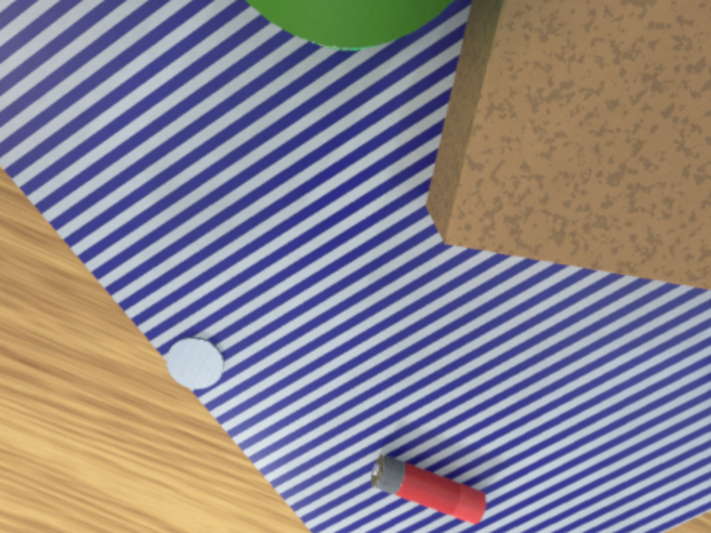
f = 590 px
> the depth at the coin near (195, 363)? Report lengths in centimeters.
24.5 cm
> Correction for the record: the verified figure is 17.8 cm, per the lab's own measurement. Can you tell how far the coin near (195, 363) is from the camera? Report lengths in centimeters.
17.8 cm
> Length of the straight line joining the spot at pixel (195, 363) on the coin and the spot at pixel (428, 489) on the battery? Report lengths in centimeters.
8.2 cm
